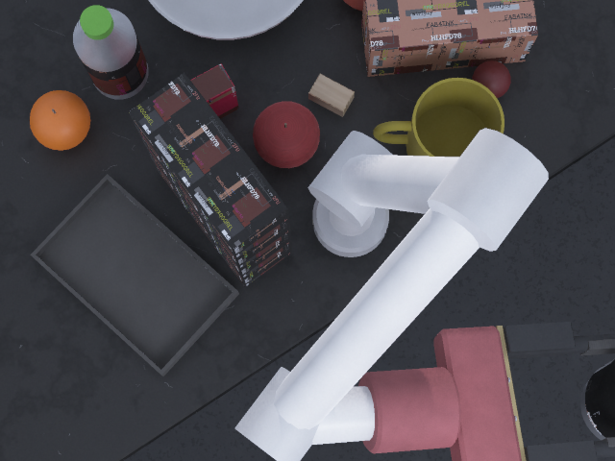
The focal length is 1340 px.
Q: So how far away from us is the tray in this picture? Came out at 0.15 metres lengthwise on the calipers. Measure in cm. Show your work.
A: Actual span ≈ 15.0 cm (from the question)
Opposite edges: (69, 213), (201, 334)
Span in pixels = sqrt((201 - 69)^2 + (334 - 213)^2) = 179 px
Distance from the camera = focal length * actual span / span in pixels = 1340 * 15.0 / 179 = 112.3 cm
